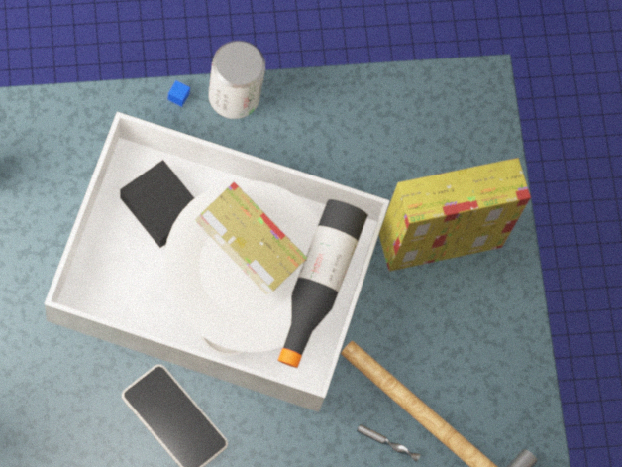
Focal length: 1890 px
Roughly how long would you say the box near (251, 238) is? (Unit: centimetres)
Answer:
14
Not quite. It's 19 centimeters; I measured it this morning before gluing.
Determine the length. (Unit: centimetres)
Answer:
19
